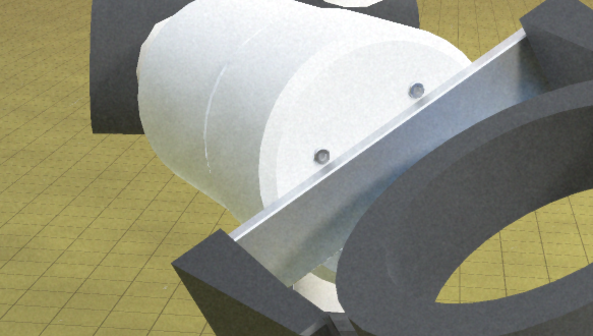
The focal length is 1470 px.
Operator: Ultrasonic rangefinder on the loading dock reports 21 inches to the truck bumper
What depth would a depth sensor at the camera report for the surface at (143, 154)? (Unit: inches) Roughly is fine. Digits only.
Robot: 48
